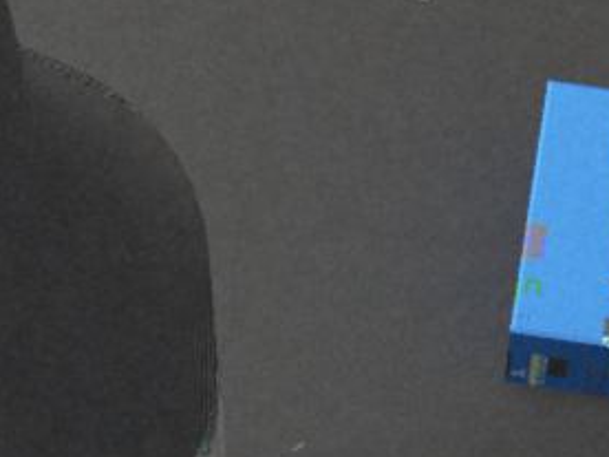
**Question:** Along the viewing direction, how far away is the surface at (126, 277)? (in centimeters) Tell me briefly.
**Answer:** Around 49.3 cm.

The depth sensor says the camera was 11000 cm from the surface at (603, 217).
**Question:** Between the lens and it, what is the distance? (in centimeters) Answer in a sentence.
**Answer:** 11000 cm can't be right. It looks like about 69.5 cm.

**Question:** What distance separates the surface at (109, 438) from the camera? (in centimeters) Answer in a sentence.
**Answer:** The depth is 50.1 cm.

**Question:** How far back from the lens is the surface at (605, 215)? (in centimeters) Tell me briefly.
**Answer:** Around 69.5 cm.

